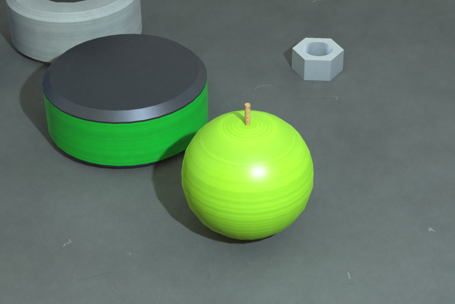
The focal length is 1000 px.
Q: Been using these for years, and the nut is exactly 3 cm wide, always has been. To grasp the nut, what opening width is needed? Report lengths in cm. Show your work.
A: Actual span ≈ 3.0 cm, as given
No estimate is needed, so the answer is 3.0 cm.
